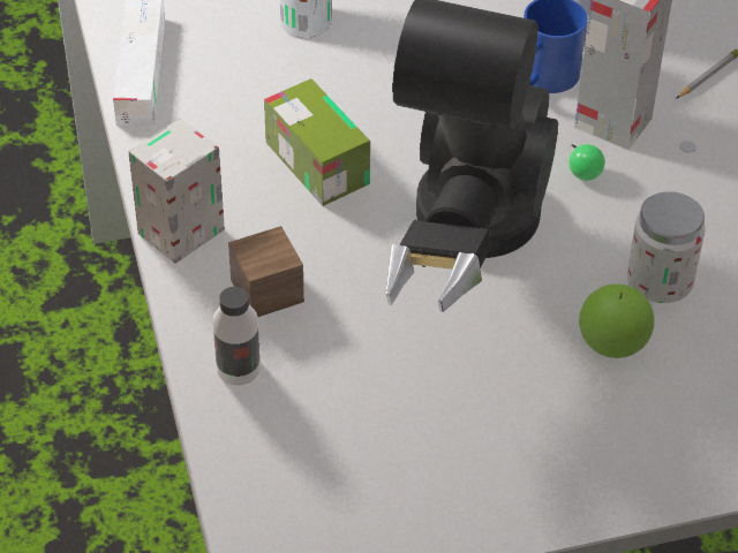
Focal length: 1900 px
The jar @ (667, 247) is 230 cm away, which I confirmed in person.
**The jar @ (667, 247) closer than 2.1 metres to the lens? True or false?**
false

